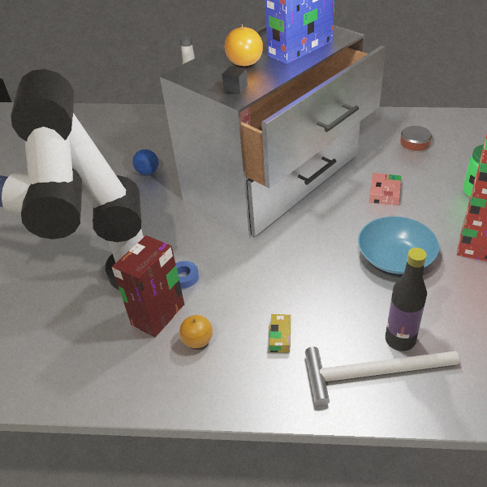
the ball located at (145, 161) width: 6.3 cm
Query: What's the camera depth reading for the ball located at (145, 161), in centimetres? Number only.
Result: 145.3
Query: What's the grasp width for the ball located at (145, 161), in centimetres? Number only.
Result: 6.3
